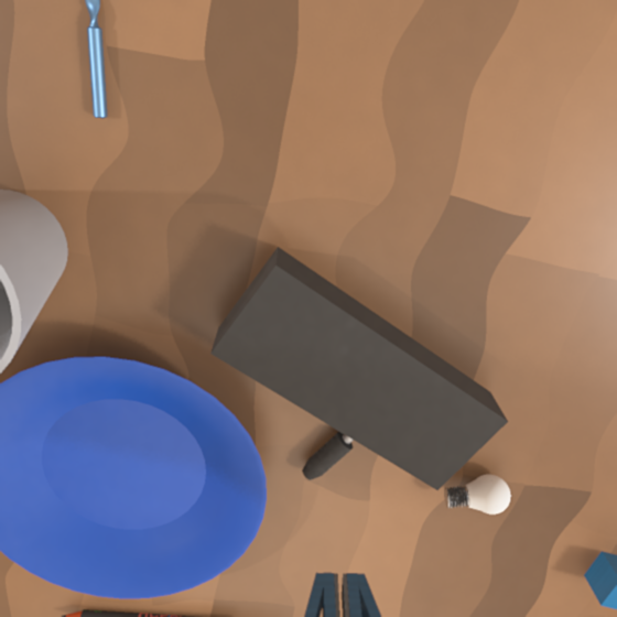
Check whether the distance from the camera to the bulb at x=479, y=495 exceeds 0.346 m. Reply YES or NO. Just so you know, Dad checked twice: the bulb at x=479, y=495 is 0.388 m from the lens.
YES.

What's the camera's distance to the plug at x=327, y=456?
0.381 m.

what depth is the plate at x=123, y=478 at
0.396 m.

